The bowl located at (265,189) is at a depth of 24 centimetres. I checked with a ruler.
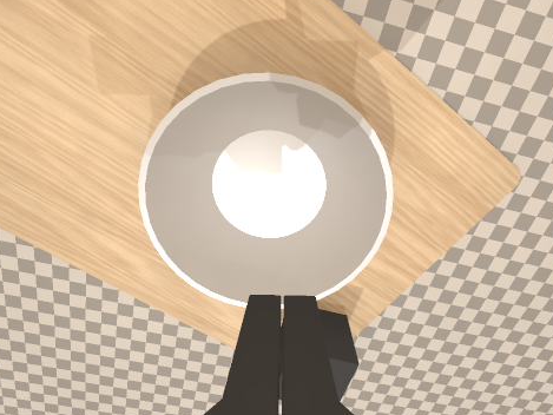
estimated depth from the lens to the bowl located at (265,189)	24 centimetres
